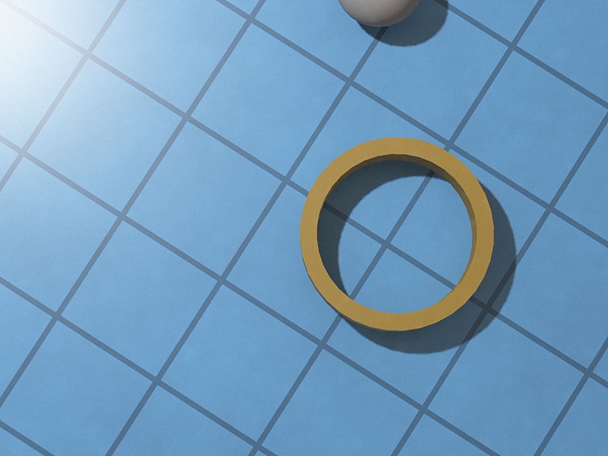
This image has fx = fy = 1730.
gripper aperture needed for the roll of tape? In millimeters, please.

~91 mm.

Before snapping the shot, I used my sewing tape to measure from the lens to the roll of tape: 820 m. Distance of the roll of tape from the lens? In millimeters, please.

About 821 mm, going by the photo. Is 820 m a typo?

